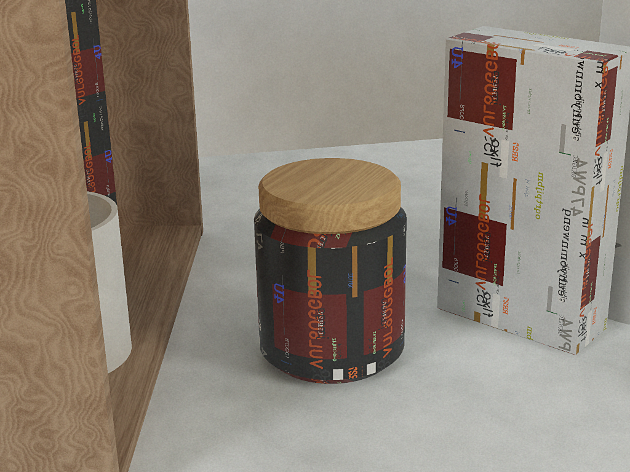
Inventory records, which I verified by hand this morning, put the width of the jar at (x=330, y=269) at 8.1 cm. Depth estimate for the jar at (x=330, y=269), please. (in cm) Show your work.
Real span ≈ 8.1 cm (as stated)
Endpoints: (256, 271), (405, 271)
Span in the image = 405 - 256 = 149 px
Focal length ≈ 1030 px
Depth = focal length × real span / span in the image = 1030 × 8.1 / 149 = 56.0 cm
